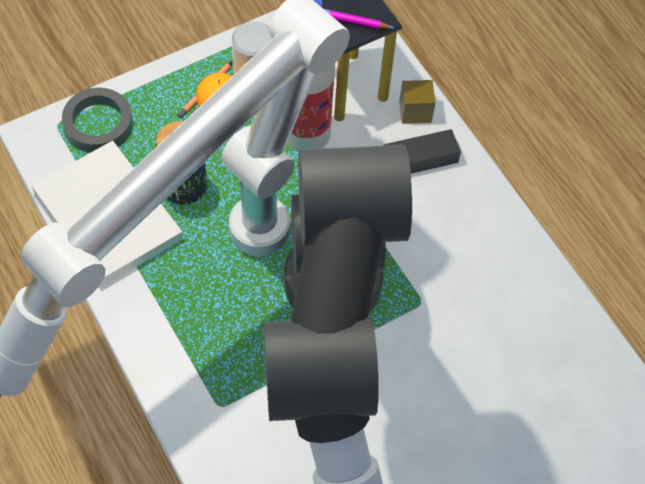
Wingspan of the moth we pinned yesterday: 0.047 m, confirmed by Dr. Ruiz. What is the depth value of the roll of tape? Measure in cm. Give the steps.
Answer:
True size ≈ 10.5 cm
Edge pixels: (63, 126), (130, 111)
Apparent size = √((130 − 63)² + (126 − 111)²) = 69 px
Focal length ≈ 1200 px
Depth = focal length × true size ÷ apparent size = 1200 × 10.5 ÷ 69 = 182.6 cm
